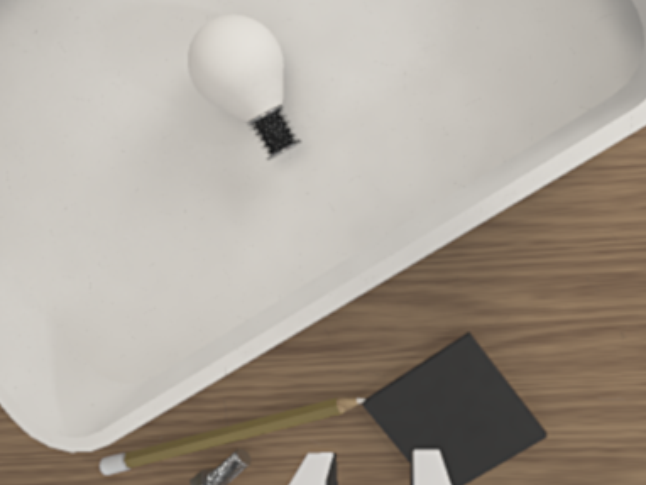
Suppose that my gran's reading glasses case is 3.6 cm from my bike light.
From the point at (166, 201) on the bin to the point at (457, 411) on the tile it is 16.4 cm.
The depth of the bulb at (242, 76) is 27.9 cm.
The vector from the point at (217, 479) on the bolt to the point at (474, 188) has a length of 19.3 cm.
